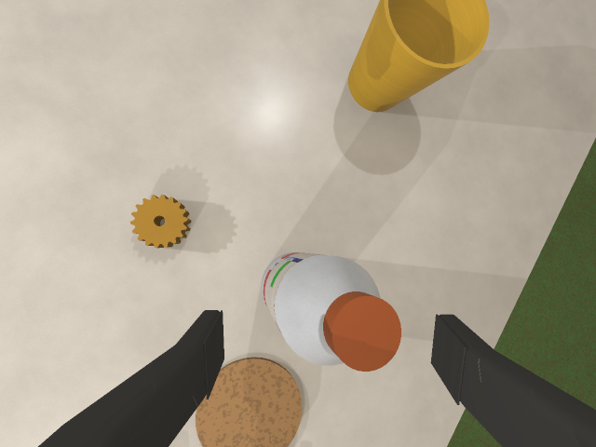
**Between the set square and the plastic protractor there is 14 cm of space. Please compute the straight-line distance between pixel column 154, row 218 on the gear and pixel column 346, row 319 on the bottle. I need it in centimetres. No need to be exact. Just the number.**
18

